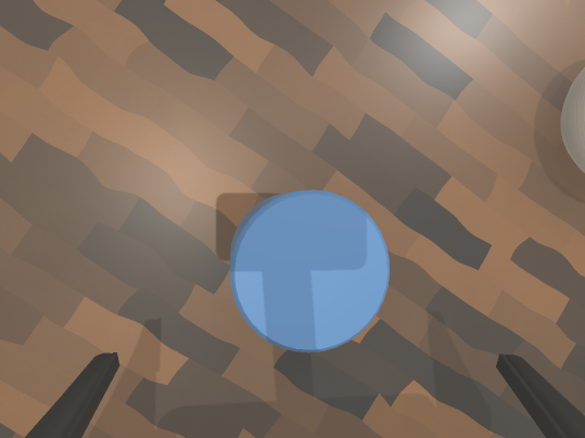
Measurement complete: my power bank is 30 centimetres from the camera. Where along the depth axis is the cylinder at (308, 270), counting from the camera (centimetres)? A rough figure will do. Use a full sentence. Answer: The camera depth at the cylinder at (308, 270) is 11 centimetres.
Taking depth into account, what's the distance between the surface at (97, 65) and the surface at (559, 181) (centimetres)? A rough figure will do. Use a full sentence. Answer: Between the surface at (97, 65) and the surface at (559, 181), the distance is 20 centimetres.
